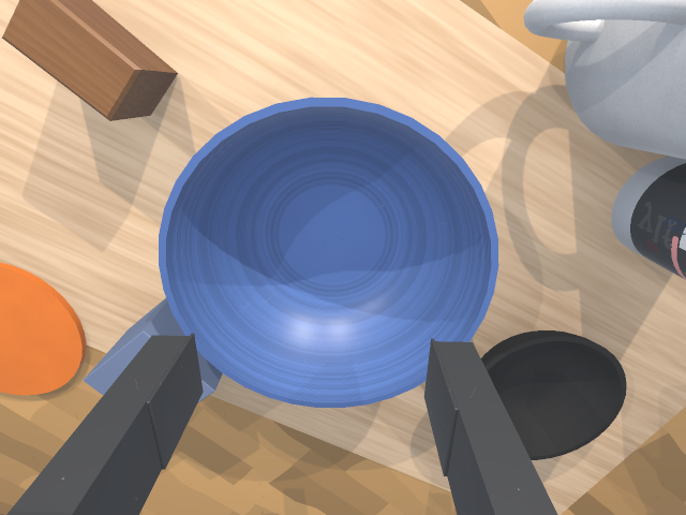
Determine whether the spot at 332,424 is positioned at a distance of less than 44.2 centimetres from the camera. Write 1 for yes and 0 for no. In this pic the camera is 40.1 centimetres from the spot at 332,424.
1
